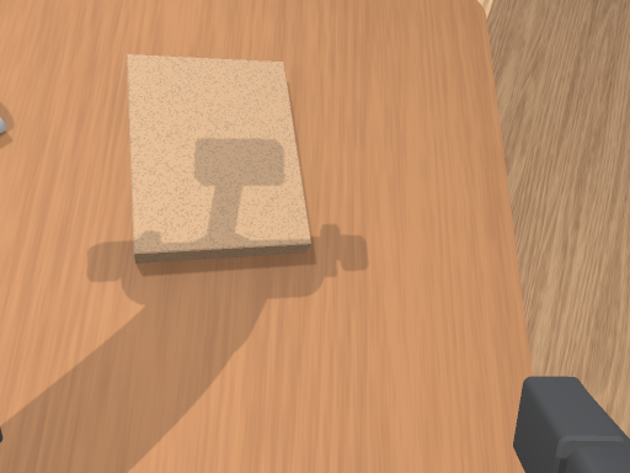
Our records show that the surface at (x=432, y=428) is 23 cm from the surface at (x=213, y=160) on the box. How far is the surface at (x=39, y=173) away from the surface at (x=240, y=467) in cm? I get 22.4 cm.
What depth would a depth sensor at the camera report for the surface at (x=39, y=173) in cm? It's 33.2 cm away.
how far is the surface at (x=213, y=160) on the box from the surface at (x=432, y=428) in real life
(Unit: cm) 23 cm, as you mentioned.
